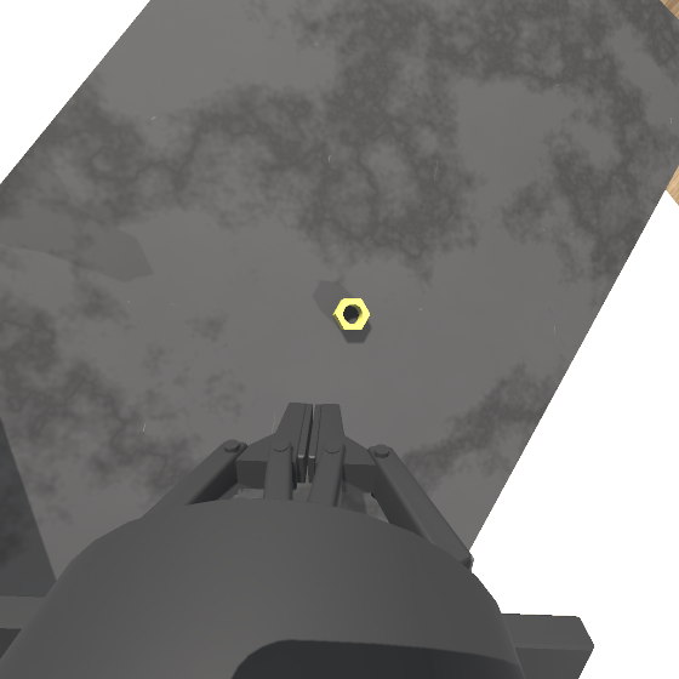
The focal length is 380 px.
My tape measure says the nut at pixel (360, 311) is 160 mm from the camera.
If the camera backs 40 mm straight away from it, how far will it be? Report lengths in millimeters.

It works out to 200 mm.

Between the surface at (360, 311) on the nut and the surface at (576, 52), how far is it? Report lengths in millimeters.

It comes to 174 mm.

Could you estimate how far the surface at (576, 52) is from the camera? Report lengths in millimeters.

The camera is 189 mm from the surface at (576, 52).

